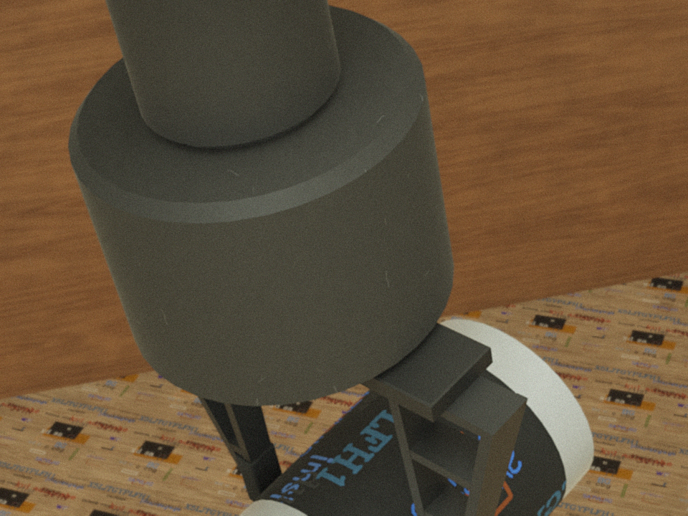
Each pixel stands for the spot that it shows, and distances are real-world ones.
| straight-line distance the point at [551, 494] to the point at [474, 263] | 72.6 inches |
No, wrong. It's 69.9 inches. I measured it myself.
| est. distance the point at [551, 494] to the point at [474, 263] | 69.9 inches |
